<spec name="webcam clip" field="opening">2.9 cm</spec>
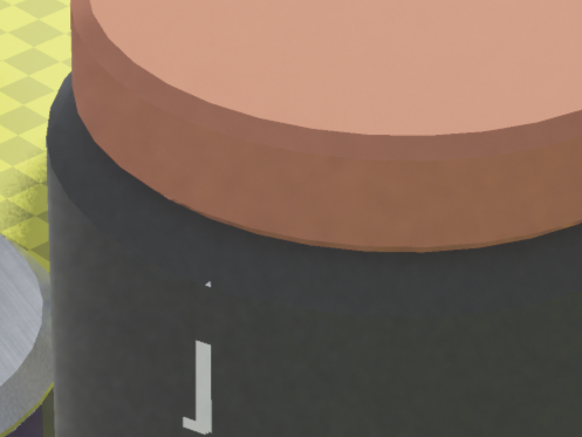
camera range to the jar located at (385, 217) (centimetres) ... 37
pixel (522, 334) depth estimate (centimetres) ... 37.7
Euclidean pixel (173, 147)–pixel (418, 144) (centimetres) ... 2.8
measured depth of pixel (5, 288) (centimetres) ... 53.6
